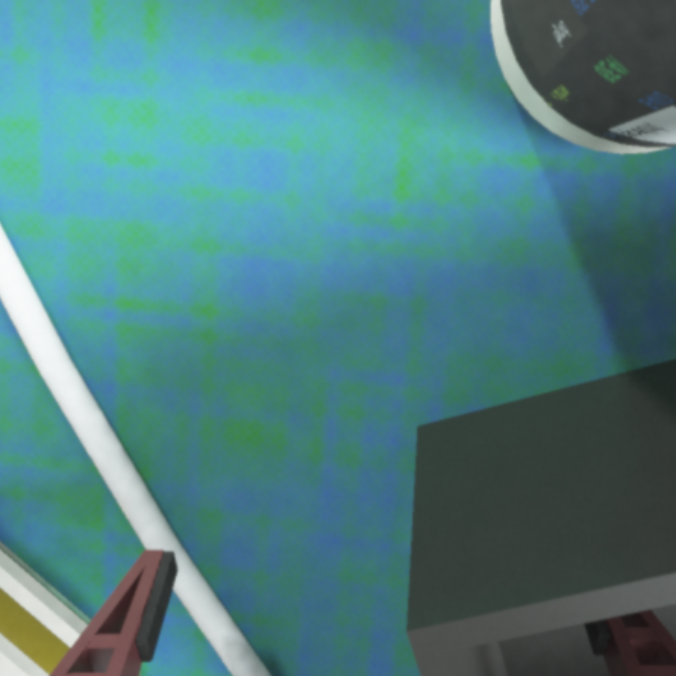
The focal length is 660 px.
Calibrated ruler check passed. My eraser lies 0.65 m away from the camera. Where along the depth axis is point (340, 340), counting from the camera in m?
0.12

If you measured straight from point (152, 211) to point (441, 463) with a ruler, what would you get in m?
0.07

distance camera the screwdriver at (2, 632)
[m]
0.12

